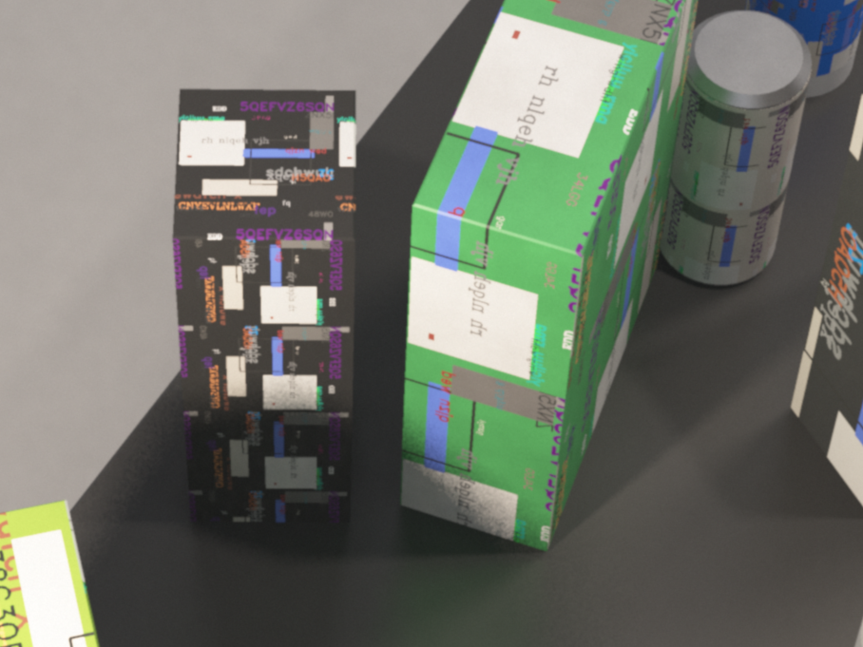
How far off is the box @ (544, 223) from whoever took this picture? The range from the camera to the box @ (544, 223) is 113.1 centimeters.
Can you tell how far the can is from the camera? Along the camera's viewing axis, the can is 129.1 centimeters out.
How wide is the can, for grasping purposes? The physical width of the can comes out to 5 centimeters.
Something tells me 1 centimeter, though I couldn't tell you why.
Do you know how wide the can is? The physical width of the can comes out to 5 centimeters.
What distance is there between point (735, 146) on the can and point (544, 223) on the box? Taking depth into account, point (735, 146) on the can and point (544, 223) on the box are 18.6 centimeters apart.
